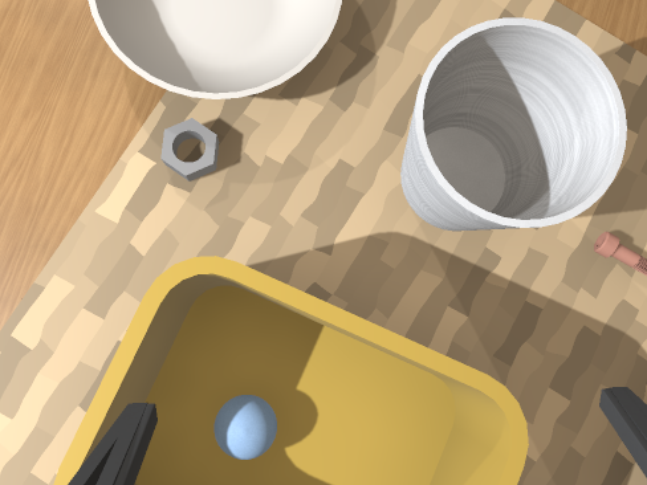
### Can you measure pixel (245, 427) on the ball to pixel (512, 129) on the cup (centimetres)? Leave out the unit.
19

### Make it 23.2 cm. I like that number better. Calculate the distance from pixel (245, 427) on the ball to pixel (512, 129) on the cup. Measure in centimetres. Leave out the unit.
19

